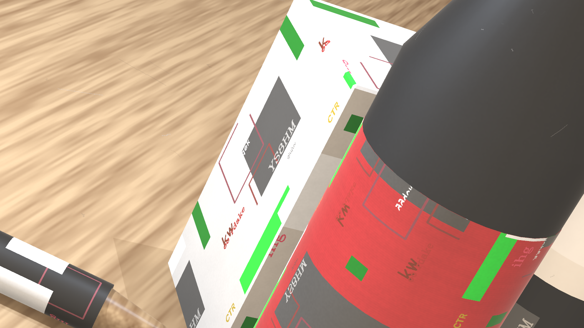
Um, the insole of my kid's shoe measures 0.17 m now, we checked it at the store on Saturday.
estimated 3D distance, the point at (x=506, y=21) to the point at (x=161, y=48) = 0.35 m.
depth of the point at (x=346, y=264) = 0.33 m.
